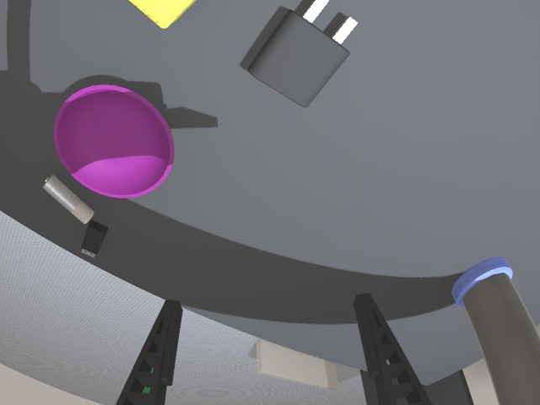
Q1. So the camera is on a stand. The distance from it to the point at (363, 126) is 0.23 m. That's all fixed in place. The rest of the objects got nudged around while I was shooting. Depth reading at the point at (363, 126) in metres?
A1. 0.23 m.

